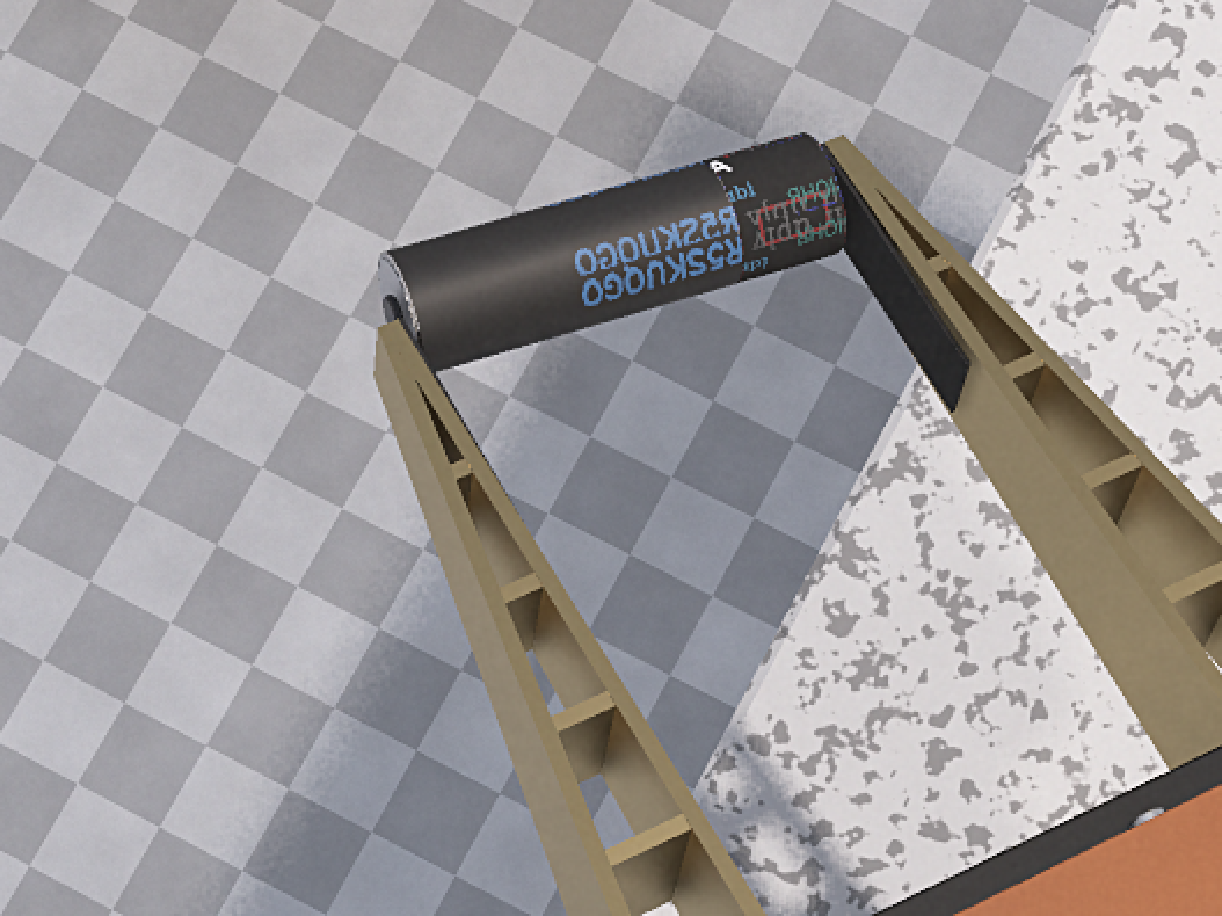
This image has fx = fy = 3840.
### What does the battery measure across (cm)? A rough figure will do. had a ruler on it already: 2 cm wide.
2 cm wide.

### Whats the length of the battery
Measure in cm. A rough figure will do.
7 cm end to end.

